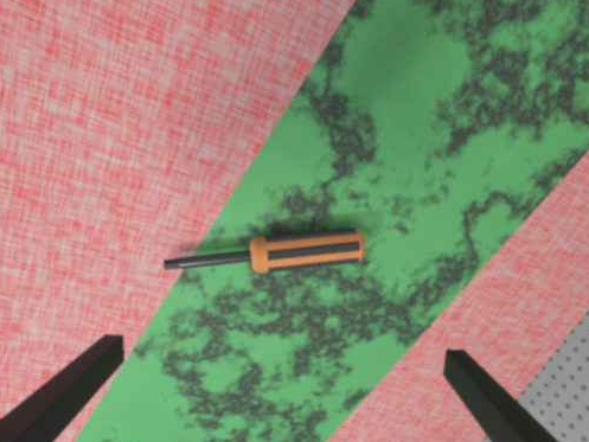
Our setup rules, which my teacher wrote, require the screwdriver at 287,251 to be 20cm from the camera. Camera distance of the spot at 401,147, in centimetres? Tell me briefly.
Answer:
It's roughly 22.2cm from the lens.
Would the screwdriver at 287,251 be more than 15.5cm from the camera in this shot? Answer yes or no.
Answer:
yes
